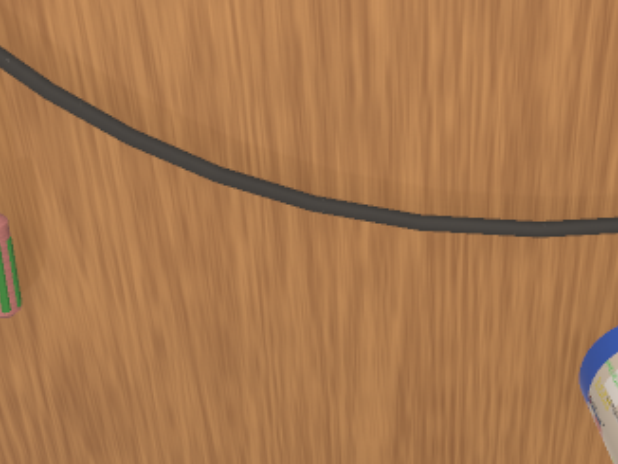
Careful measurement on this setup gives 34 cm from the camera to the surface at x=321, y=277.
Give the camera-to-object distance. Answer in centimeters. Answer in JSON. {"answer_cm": 34}
